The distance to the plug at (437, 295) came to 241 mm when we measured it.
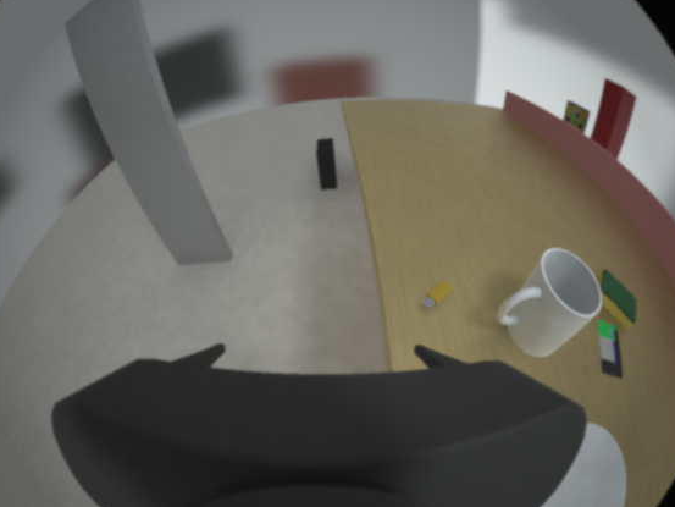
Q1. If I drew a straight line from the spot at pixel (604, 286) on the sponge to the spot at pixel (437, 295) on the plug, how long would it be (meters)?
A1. 0.257 meters

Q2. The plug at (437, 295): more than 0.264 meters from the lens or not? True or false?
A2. False

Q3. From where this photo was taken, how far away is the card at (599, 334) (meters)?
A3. 0.187 meters

